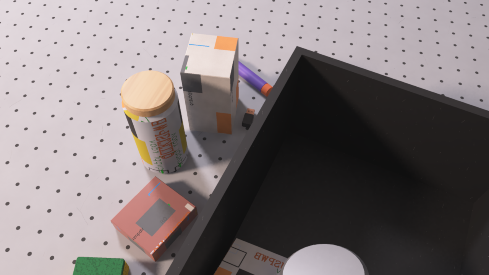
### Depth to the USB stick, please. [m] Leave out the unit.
0.674

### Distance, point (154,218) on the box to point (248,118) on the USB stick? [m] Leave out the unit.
0.213

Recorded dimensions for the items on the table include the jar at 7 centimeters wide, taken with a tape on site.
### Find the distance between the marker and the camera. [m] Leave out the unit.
0.745

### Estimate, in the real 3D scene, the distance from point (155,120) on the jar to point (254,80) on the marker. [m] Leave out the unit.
0.25

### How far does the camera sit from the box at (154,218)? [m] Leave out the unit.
0.592

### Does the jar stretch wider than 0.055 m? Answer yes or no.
yes

